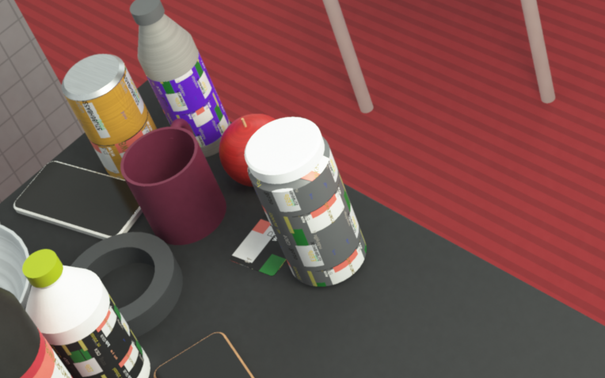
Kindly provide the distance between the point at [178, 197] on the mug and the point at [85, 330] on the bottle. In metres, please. approximately 0.187 meters
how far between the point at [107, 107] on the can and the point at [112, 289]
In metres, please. approximately 0.177 meters
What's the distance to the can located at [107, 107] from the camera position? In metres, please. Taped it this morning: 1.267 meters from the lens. 1.267 meters
